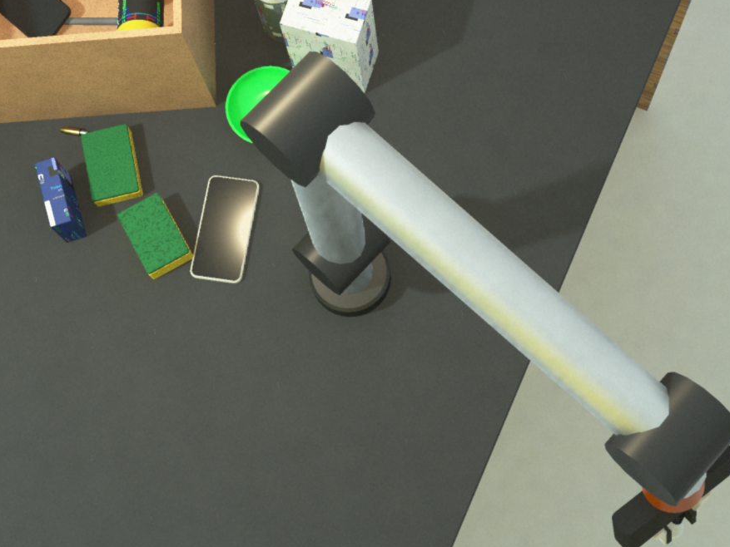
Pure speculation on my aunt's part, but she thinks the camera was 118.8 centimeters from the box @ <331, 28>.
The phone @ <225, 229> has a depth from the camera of 158.4 centimeters.
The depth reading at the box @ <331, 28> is 148.9 centimeters.
